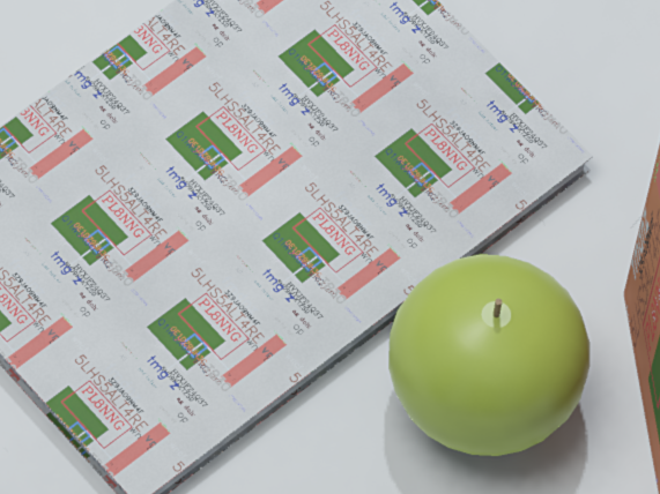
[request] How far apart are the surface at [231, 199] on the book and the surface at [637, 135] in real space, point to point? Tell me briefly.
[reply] 0.5 feet
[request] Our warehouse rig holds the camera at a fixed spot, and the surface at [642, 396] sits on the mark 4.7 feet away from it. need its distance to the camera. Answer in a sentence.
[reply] It's 4.7 feet, as stated.
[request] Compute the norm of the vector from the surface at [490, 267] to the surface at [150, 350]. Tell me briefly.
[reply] 0.4 feet
